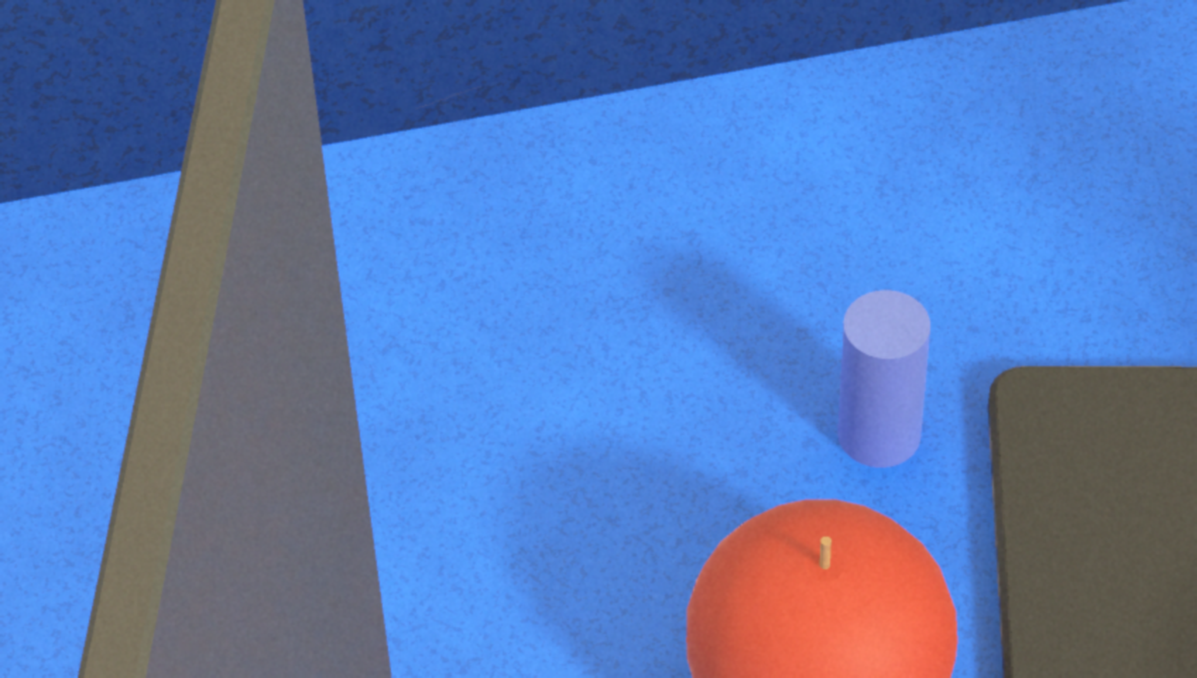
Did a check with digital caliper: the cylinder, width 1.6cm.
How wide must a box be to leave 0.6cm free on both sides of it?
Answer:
2.8cm
